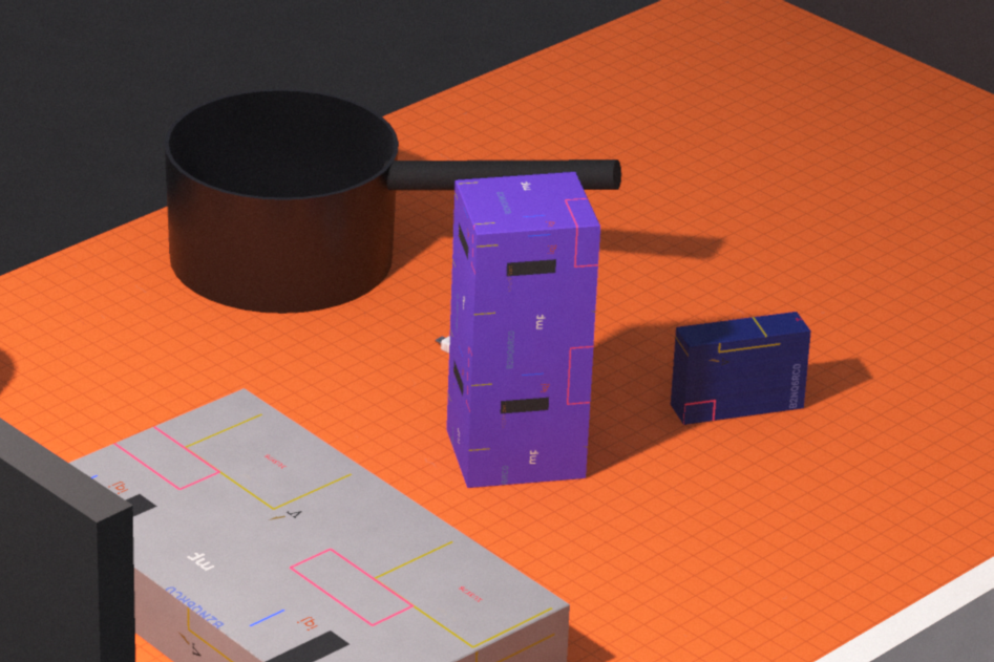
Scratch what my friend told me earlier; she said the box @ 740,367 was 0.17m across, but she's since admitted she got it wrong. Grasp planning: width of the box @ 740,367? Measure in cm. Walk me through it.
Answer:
Distance ≈ 249.6 cm
Endpoints: (672, 376), (808, 359)
Apparent span = sqrt((808 - 672)^2 + (376 - 359)^2) = 137 px
Focal length ≈ 3640 px
Real span = distance * apparent span / focal length = 249.6 * 137 / 3640 = 9.4 cm
